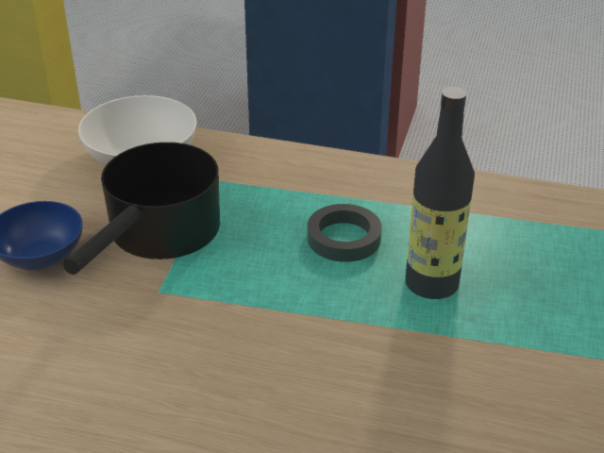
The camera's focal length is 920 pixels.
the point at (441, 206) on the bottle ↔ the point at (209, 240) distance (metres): 0.37
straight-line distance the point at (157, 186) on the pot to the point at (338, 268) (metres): 0.333
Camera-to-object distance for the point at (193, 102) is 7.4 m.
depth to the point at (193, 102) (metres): 7.4
